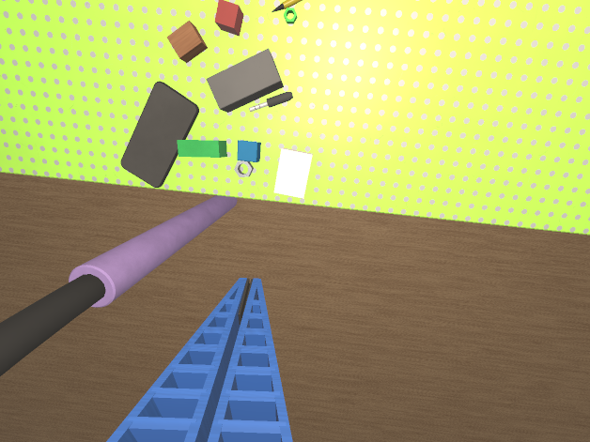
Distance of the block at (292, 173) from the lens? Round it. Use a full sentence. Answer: The camera is separated from the block at (292, 173) by 15 inches.
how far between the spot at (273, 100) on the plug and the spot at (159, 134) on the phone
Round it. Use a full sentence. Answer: The direct distance between the spot at (273, 100) on the plug and the spot at (159, 134) on the phone works out to 8 inches.
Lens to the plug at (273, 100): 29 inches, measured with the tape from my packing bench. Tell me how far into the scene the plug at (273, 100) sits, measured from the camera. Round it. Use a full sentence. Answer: The plug at (273, 100) has a depth from the camera of 29 inches.
